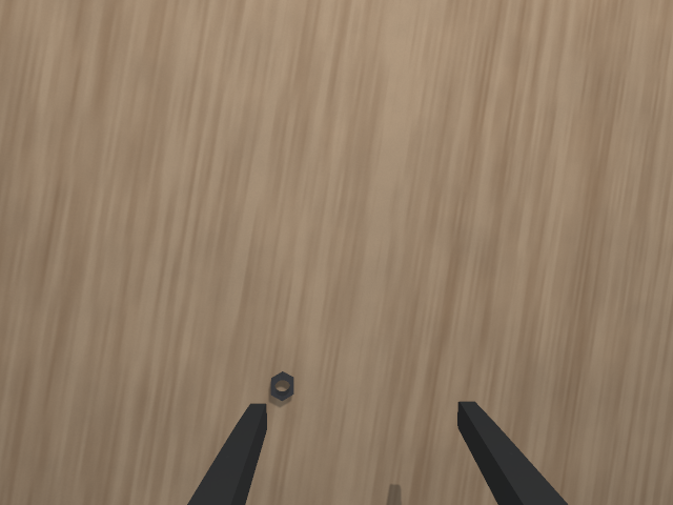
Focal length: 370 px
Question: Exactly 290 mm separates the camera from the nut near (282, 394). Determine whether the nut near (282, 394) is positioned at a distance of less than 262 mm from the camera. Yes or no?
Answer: No.

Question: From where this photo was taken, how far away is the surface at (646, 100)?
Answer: 337 mm.

